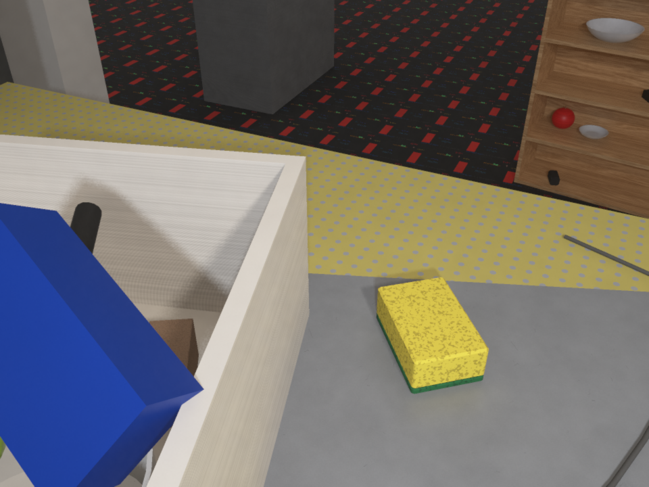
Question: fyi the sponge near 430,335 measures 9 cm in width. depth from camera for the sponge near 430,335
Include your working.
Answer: Physical size ≈ 9.0 cm (given)
Edge pixels: (392, 351), (468, 316)
Size in pixels = √((468 - 392)² + (351 - 316)²) = 84 px
Focal length ≈ 650 px
Depth = focal length × physical size / size in pixels = 650 × 9.0 / 84 = 69.6 cm
